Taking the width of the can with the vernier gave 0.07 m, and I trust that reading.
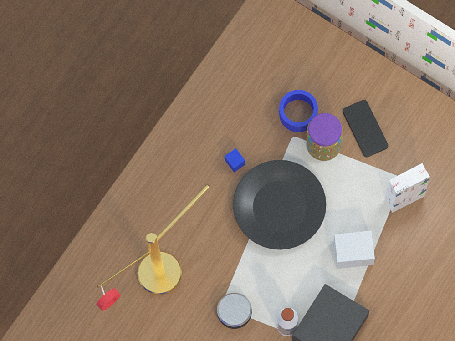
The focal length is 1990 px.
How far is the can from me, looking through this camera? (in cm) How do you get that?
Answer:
Physical span ≈ 7.0 cm (your figure)
Edges: (217, 310), (251, 310)
Span in the image = 251 - 217 = 34 px
Distance = focal length · physical span / span in the image = 1990 · 7.0 / 34 = 409.7 cm
